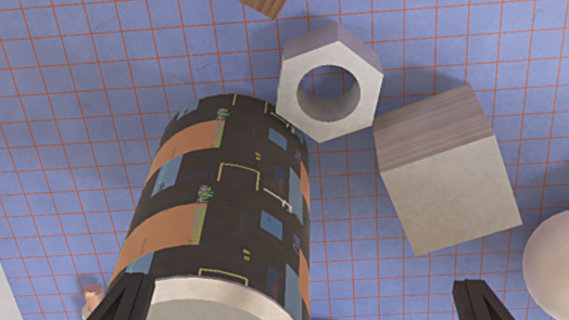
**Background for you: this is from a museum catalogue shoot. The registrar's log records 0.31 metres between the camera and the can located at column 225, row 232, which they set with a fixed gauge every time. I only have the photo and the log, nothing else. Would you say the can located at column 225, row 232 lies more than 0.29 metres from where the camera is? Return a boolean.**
True

